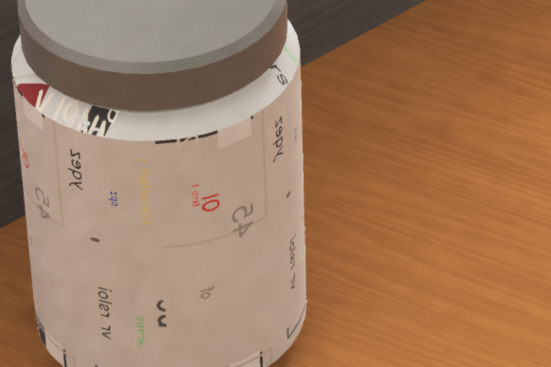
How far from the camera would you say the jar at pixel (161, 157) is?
760 millimetres
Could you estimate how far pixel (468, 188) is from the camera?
884 millimetres
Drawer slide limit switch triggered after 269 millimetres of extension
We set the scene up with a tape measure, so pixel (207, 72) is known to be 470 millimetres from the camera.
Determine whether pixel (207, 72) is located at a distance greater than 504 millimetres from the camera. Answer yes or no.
no
